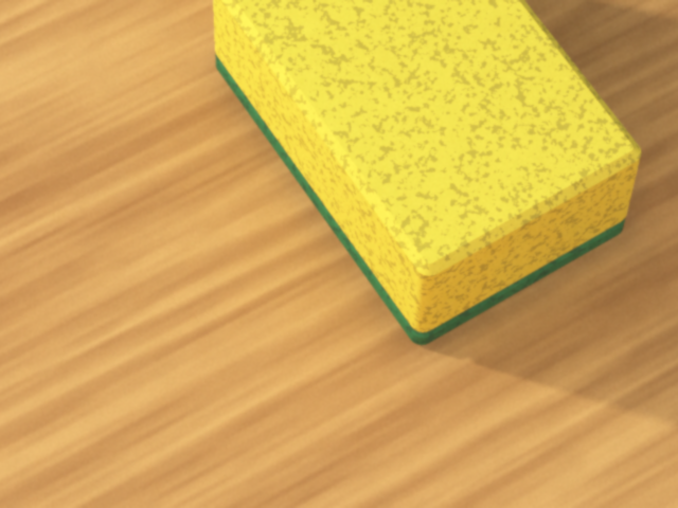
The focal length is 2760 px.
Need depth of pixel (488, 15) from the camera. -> 632 mm
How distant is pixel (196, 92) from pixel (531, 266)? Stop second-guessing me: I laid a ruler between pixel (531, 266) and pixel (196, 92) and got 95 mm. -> 95 mm
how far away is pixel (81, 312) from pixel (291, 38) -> 80 mm
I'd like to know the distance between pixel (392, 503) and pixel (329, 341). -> 43 mm
